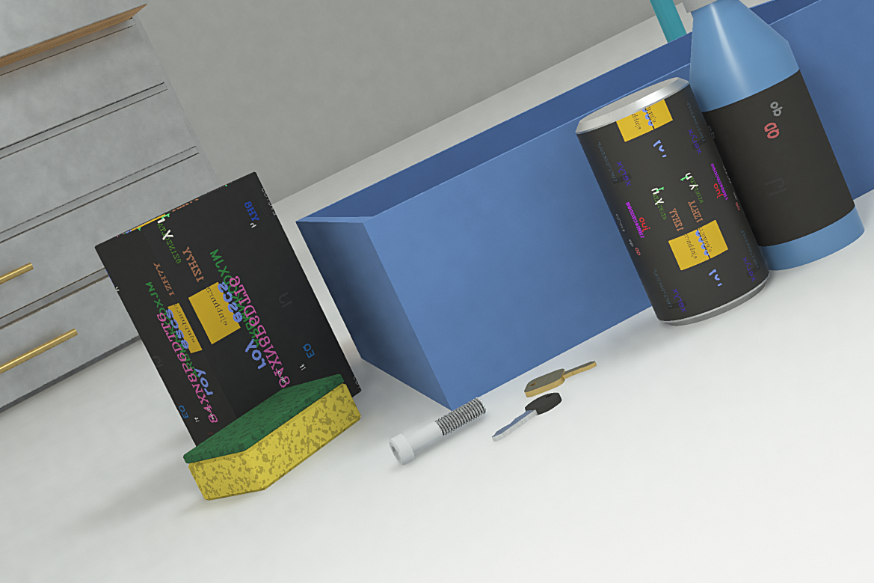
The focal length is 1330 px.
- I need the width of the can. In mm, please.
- 64mm
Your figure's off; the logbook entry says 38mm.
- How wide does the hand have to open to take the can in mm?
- 38mm
